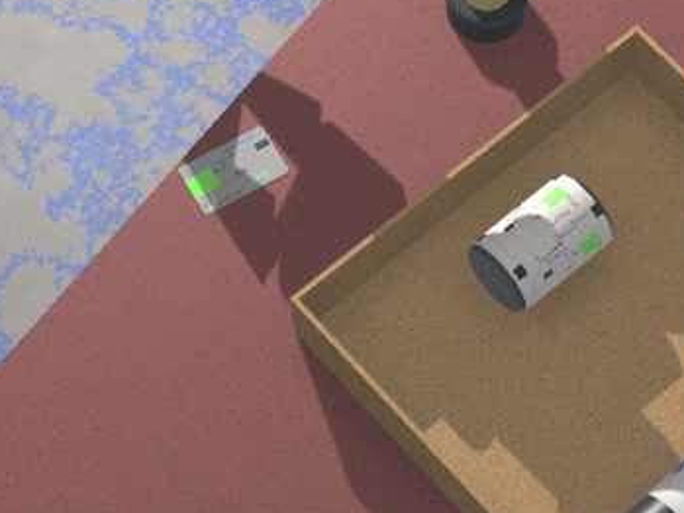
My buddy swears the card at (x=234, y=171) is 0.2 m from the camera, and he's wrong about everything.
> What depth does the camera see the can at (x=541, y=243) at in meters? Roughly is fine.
2
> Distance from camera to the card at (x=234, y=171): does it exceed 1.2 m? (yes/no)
Yes
